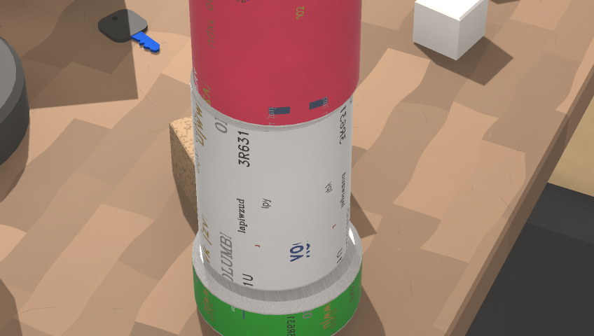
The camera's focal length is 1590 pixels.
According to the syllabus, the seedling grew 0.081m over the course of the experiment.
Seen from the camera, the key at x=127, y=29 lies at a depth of 0.974m.
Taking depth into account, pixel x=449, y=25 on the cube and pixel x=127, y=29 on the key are 0.197m apart.
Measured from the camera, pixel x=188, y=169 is 0.847m away.
